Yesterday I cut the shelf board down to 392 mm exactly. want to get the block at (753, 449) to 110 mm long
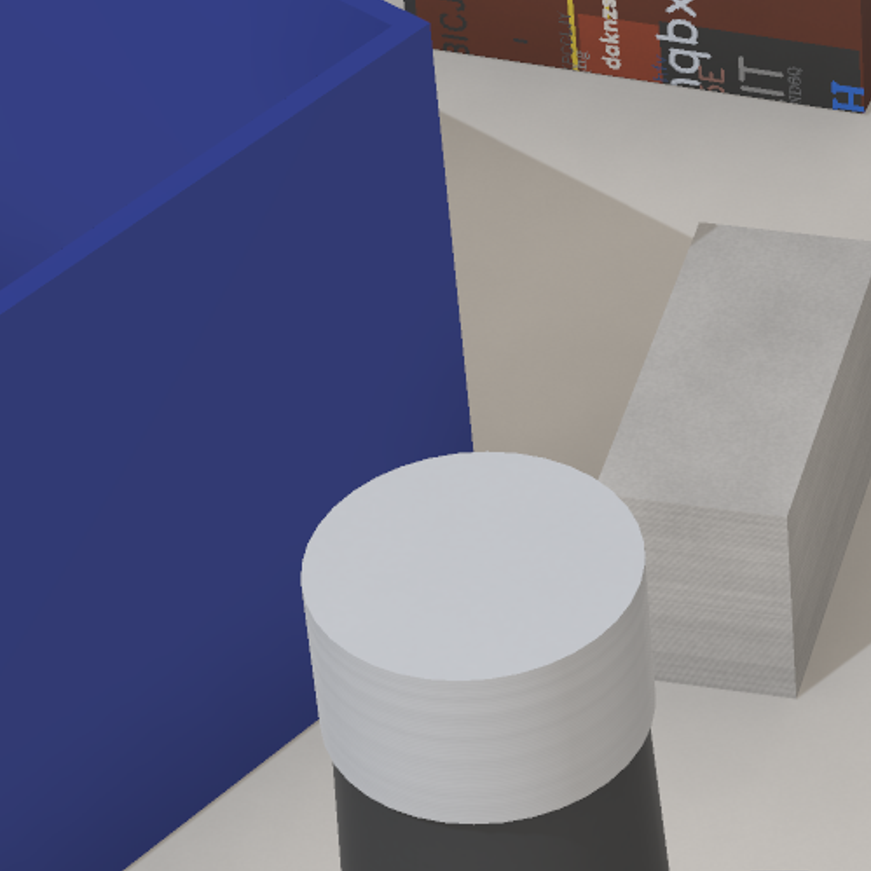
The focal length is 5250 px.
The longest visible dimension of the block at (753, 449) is 84 mm.
